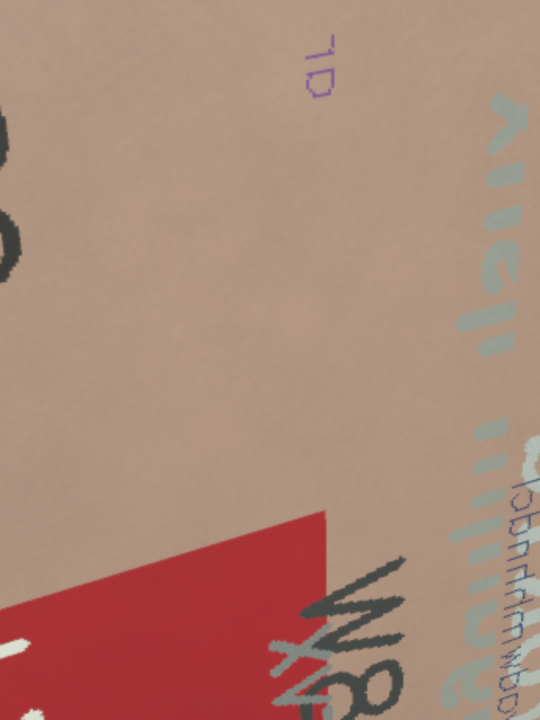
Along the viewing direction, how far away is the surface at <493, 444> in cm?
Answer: ~21.1 cm
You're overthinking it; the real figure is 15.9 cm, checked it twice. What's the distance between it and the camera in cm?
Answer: 15.9 cm
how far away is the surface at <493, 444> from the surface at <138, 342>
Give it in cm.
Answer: ~4 cm
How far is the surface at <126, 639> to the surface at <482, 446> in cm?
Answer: ~3.8 cm
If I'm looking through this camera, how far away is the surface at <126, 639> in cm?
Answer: ~15.1 cm
